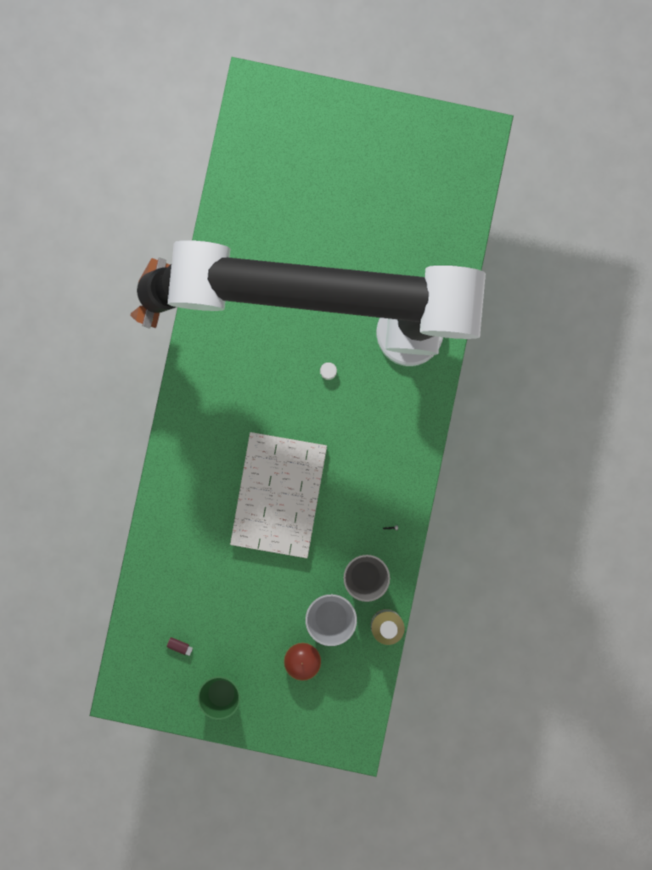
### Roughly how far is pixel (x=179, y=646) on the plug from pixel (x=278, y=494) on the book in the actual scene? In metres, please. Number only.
0.3

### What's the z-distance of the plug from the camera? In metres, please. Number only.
3.1

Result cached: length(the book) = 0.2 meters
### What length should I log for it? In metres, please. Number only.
0.2

